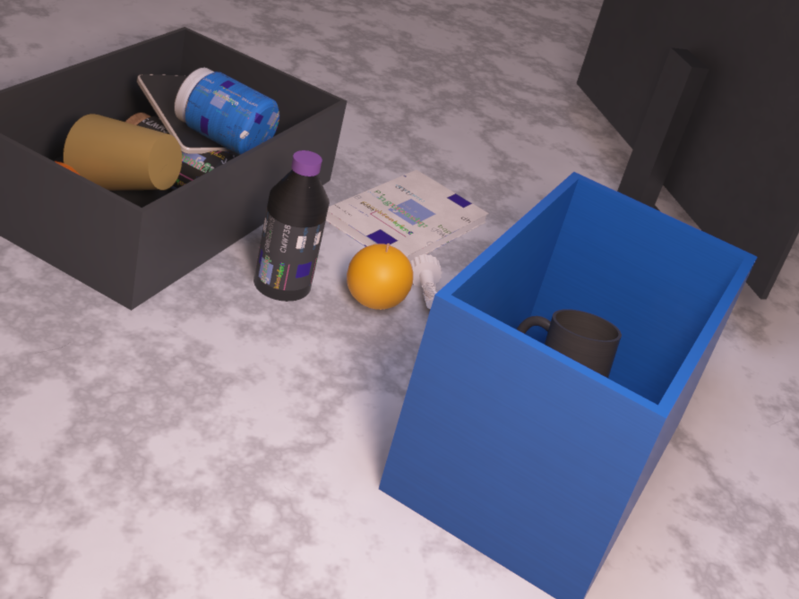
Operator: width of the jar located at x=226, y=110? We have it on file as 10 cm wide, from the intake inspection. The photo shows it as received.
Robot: It's 10 cm, as stated.
